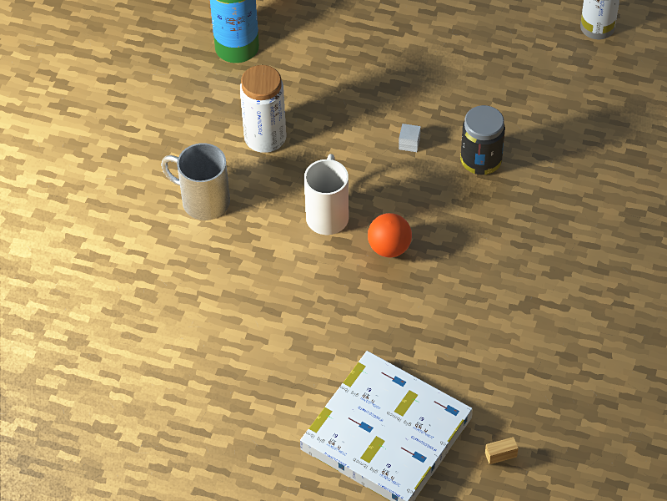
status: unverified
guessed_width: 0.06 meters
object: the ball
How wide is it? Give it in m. around 0.07 meters
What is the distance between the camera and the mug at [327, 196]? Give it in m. around 2.85 meters
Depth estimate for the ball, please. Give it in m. around 2.86 meters
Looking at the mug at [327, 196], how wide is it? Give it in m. around 0.07 meters
